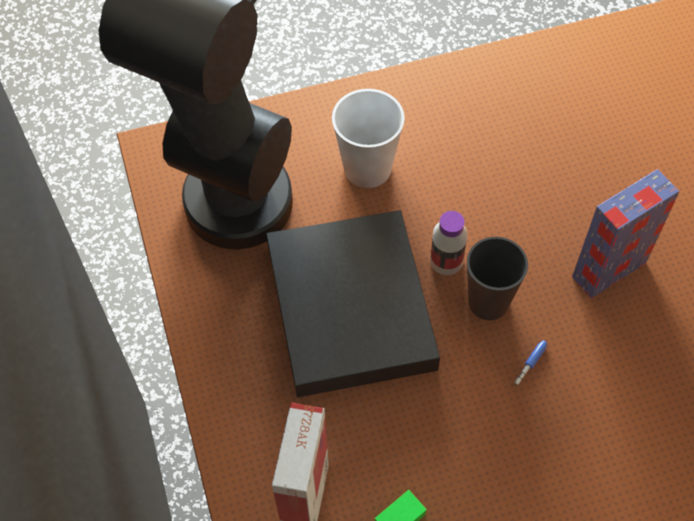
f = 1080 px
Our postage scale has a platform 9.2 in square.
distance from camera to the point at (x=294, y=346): 51.1 in
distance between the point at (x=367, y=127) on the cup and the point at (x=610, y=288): 15 in
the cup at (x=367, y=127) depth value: 57 in
